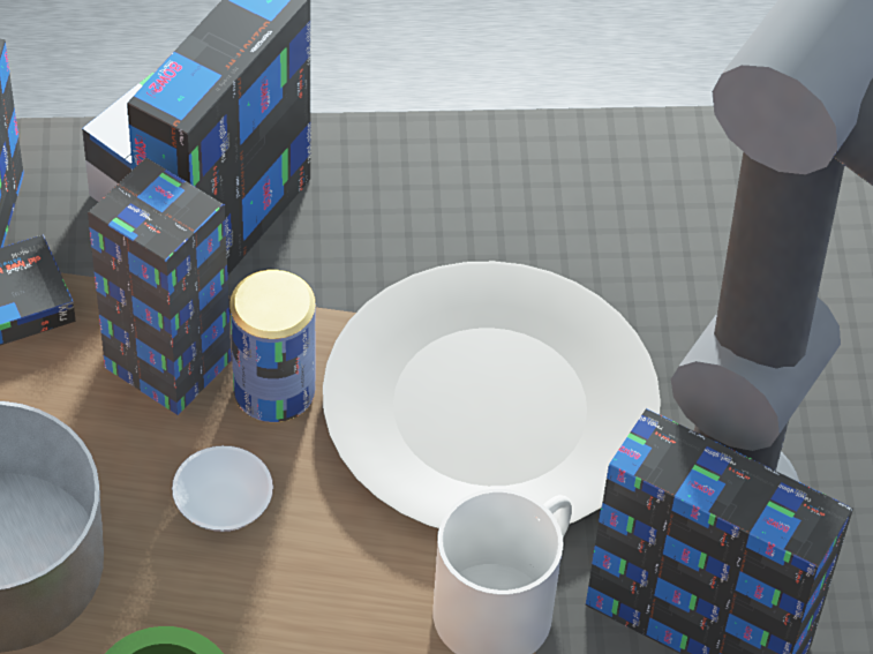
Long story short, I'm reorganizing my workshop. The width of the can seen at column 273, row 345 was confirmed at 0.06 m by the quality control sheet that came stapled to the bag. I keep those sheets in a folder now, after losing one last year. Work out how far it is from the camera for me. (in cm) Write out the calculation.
True size = 6.0 cm (given)
Edge pixels: (232, 346), (314, 346)
Size in pixels = 314 - 232 = 82 px
Focal length ~ 2680 px
Distance from the camera = focal length * true size / size in pixels = 2680 * 6.0 / 82 = 196.1 cm
